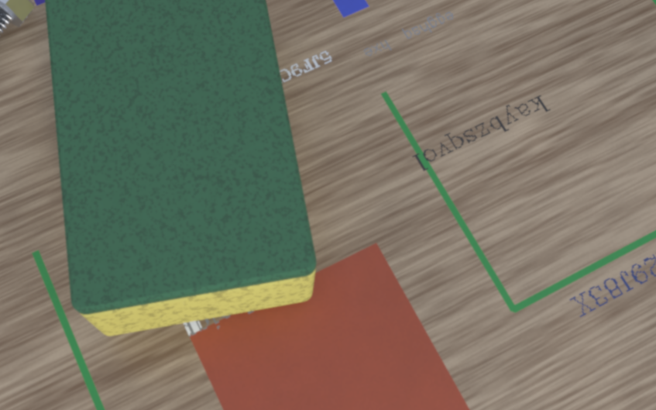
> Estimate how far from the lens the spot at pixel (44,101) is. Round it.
approximately 11 inches
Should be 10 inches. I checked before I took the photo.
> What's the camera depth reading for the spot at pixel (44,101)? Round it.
10 inches
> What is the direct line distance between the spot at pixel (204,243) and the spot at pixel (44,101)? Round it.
approximately 3 inches
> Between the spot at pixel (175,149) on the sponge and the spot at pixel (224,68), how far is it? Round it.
approximately 1 inch
